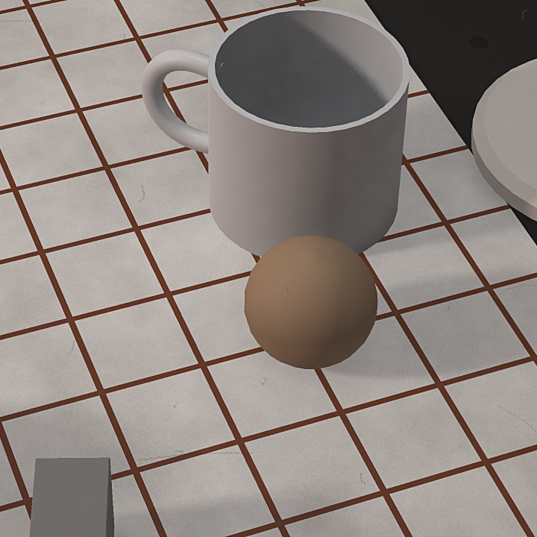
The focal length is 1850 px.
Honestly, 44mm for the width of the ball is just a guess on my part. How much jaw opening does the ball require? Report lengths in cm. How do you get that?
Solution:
Depth ≈ 77.5 cm
Edge pixels: (245, 302), (377, 302)
Size in the image = 377 - 245 = 132 px
Real size = depth × size in the image / focal length = 77.5 × 132 / 1850 = 5.5 cm
